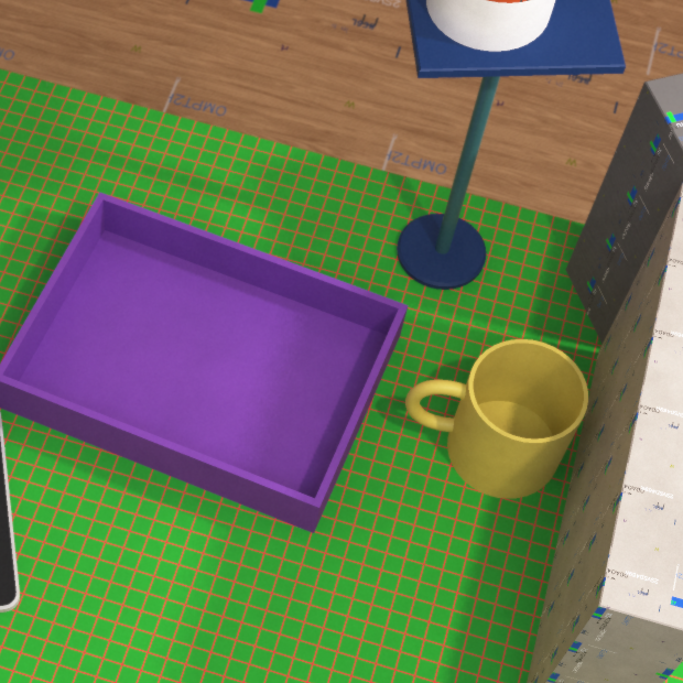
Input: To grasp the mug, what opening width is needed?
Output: Around 0.106 metres
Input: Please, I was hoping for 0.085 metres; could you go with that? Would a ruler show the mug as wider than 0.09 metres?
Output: Yes
